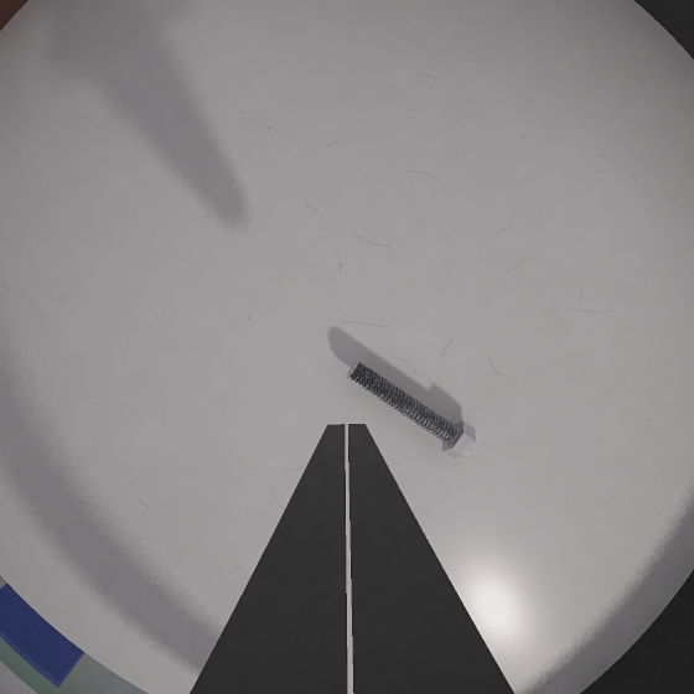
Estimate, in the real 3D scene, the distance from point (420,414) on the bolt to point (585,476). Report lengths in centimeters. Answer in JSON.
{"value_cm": 13}
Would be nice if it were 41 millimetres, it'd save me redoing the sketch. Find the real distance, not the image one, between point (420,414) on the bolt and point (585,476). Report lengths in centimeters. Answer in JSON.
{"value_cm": 13}
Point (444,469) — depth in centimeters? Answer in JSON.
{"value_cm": 16.5}
